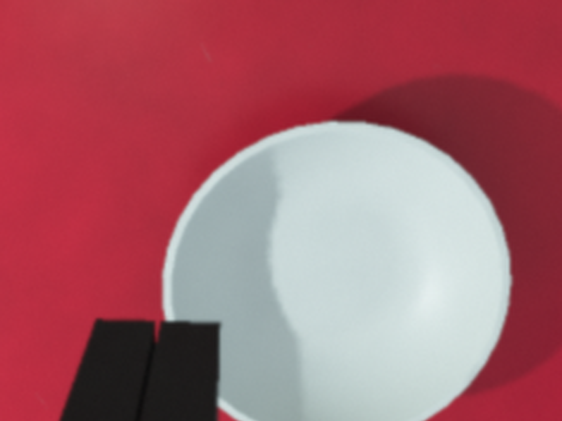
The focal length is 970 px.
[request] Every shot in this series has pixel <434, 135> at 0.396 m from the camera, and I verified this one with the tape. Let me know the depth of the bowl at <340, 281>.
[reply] 0.408 m
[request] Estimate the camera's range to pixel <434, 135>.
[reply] 0.396 m
